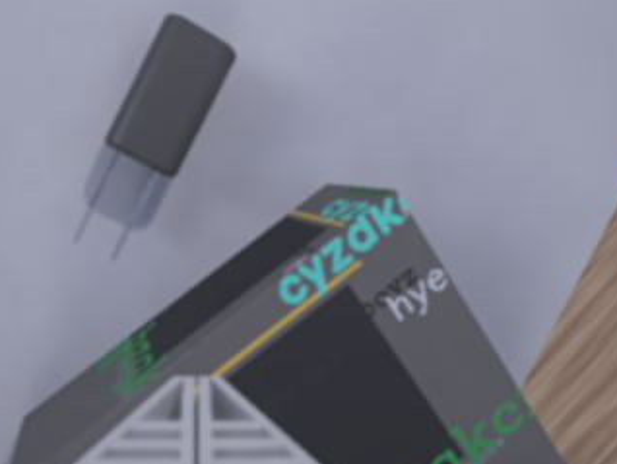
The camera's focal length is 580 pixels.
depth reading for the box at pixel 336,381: 15.7 cm
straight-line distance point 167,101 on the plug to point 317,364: 8.1 cm
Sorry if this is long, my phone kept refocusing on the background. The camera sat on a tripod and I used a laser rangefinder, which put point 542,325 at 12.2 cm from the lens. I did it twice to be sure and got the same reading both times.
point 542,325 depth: 12.2 cm
